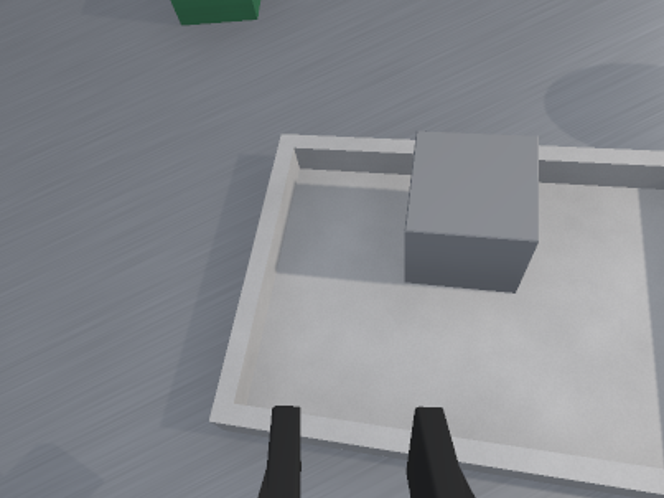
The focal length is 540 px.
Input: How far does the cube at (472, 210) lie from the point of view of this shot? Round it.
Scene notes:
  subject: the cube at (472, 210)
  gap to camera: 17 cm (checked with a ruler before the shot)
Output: 17 cm
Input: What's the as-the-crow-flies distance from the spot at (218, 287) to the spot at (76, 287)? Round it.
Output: 6 cm
